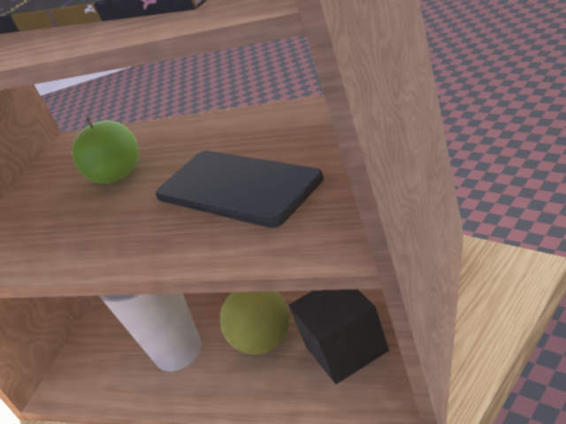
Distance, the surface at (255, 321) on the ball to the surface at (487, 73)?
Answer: 187cm
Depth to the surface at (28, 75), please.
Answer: 39cm
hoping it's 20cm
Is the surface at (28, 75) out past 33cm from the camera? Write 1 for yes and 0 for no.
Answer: 1
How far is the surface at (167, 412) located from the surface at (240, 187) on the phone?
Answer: 24cm
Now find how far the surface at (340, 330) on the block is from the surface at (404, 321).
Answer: 13cm
